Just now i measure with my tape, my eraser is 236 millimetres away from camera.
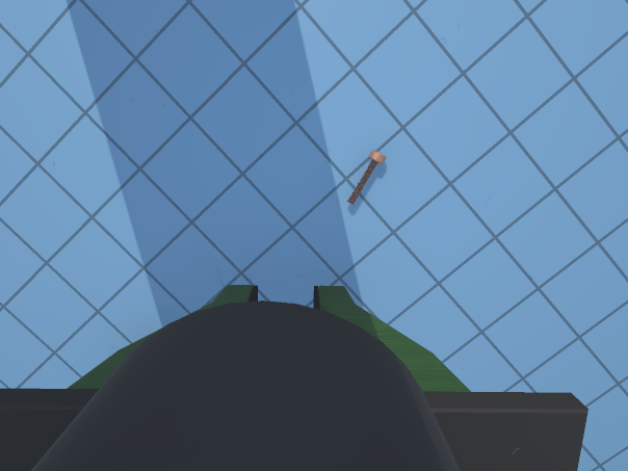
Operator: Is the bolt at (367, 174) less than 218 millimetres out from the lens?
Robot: yes
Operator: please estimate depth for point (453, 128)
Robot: Roughly 151 millimetres from the viewpoint.
